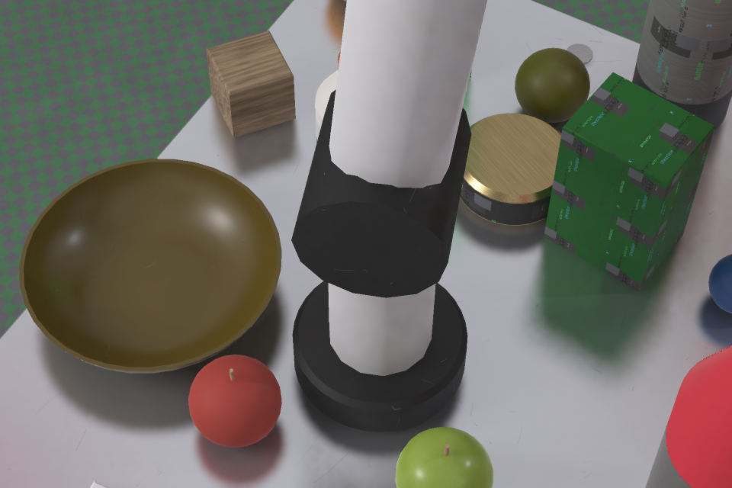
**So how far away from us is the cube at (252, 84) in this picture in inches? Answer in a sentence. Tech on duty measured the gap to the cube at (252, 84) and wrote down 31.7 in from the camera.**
No need to estimate: it's 31.7 in.

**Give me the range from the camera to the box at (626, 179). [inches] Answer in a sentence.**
The depth is 28.2 in.

